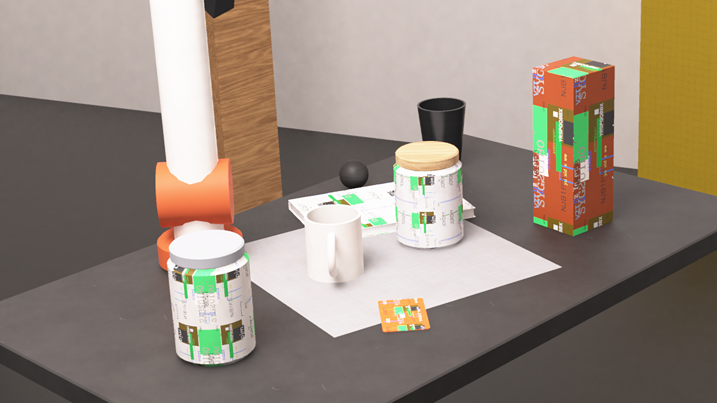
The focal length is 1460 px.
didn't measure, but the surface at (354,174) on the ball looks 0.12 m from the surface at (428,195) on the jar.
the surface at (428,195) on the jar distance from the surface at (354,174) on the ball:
0.26 m
